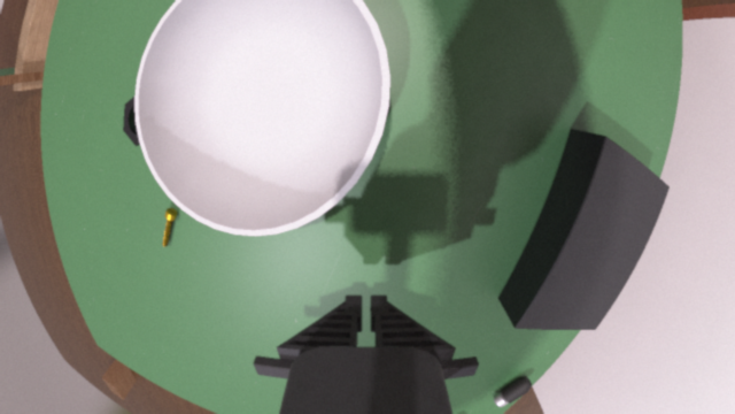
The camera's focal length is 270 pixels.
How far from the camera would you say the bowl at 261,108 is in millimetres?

~140 mm

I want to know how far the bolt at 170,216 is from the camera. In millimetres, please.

~160 mm

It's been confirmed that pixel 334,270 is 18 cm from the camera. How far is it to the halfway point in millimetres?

90 mm

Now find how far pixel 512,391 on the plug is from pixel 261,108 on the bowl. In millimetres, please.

~344 mm

